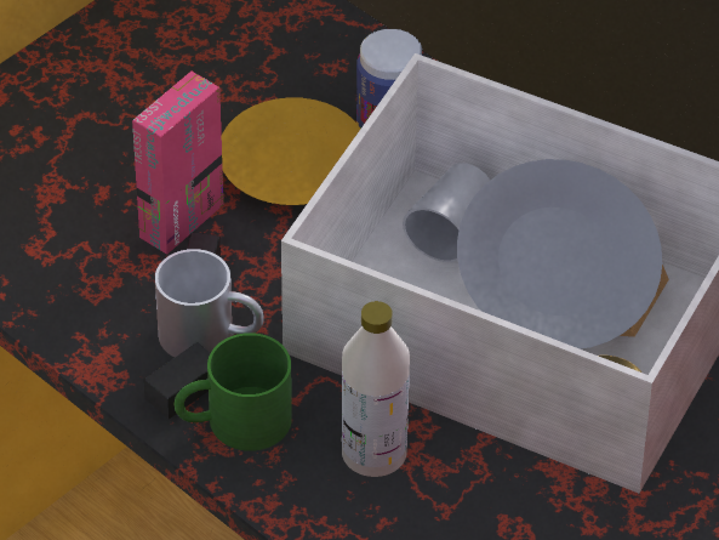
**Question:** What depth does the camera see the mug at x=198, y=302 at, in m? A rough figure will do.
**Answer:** 3.4

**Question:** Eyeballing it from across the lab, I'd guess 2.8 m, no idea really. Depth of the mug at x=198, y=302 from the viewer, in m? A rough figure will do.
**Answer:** 3.4

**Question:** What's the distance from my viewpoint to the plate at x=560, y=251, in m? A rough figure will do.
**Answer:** 3.3

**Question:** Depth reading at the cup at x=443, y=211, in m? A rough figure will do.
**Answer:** 3.4

